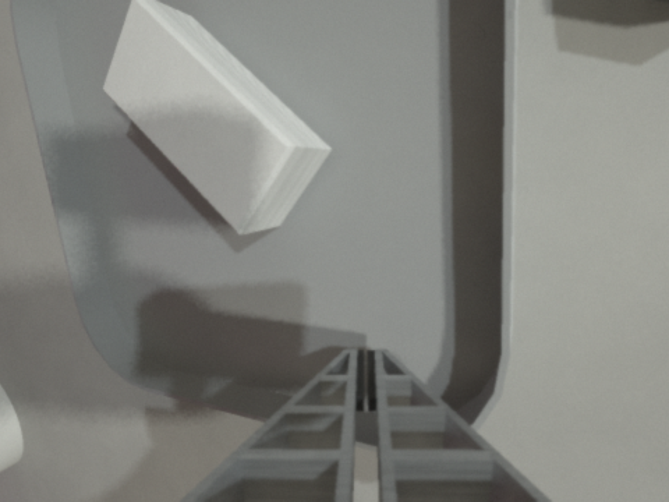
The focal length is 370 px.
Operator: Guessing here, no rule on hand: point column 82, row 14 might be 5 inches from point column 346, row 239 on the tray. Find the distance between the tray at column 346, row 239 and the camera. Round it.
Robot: The distance between the lens and the tray at column 346, row 239 is 5 inches.
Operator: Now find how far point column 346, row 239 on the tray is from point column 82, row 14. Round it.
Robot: Measured in 3D, the distance from point column 346, row 239 on the tray to point column 82, row 14 is 6 inches.
